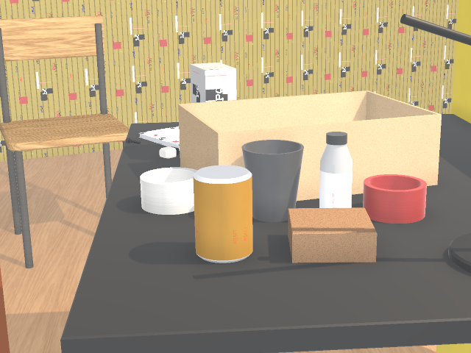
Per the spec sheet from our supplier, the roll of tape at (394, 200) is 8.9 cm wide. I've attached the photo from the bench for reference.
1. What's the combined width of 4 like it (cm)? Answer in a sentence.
That would be 35.6 cm.
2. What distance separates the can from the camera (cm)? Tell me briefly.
91.1 cm from the camera.
